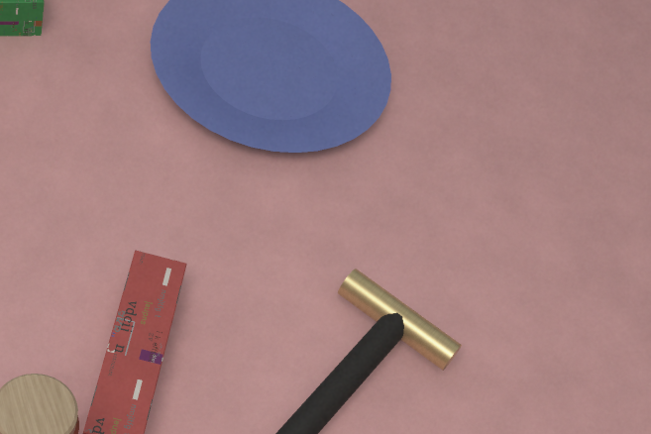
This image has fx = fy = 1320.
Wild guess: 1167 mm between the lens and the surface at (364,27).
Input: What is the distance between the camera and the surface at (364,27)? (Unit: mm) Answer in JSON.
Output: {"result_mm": 1330}
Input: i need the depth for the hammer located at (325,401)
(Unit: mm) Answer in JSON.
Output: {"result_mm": 1039}
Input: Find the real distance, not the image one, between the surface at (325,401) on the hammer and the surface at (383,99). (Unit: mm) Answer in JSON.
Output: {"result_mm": 353}
